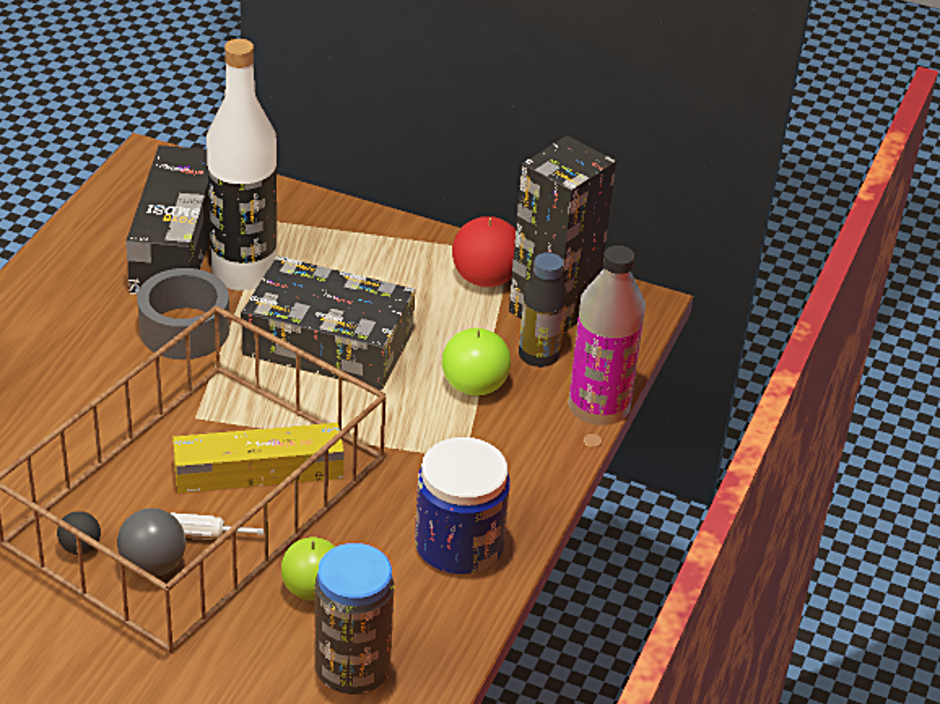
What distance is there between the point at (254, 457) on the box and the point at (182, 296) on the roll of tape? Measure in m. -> 0.3
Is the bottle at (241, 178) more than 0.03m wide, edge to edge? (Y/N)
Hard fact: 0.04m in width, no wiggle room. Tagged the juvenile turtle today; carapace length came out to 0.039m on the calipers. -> Y
